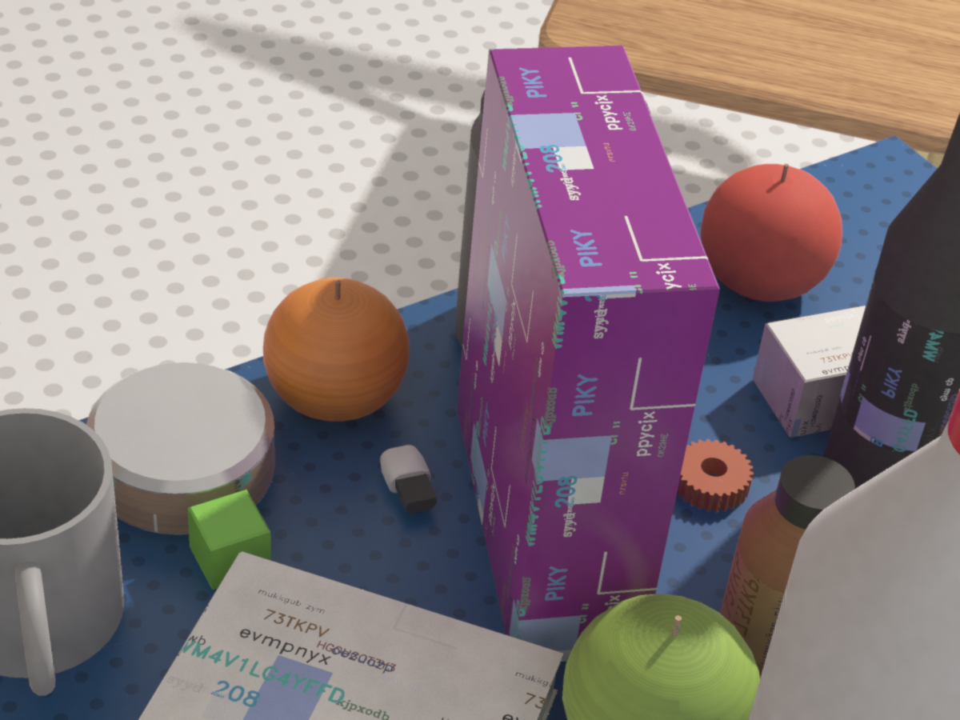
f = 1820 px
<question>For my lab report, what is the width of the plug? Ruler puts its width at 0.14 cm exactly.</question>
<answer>It looks closer to 2 cm, so I'd double-check that 0.14 cm.</answer>
